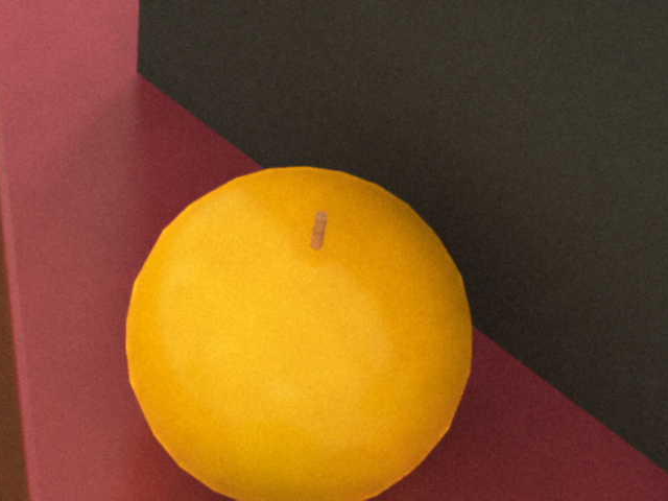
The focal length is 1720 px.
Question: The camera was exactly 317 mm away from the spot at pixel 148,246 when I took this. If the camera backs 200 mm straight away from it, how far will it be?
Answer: 517 mm.

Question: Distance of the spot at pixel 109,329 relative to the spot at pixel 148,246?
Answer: 20 mm.

